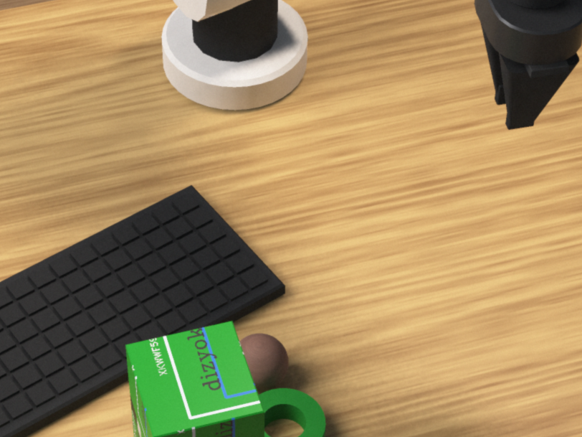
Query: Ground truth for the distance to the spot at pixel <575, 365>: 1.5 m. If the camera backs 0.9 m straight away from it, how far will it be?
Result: That would be 2.4 m.
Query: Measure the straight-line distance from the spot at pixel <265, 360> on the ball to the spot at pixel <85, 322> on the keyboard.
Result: I get 0.17 m.
